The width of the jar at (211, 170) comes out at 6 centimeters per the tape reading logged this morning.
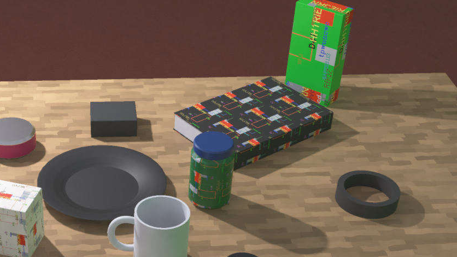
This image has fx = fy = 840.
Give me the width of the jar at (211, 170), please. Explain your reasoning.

Physical span = 6.0 cm (as stated)
So the width is 6.0 cm.
